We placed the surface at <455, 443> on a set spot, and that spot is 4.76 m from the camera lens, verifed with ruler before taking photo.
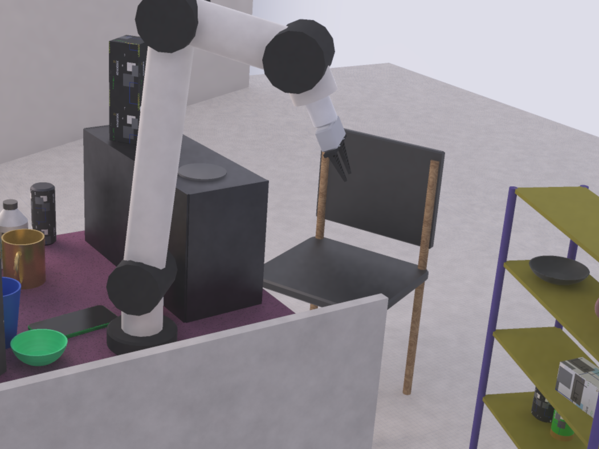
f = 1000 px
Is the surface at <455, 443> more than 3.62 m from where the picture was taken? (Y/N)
Y.
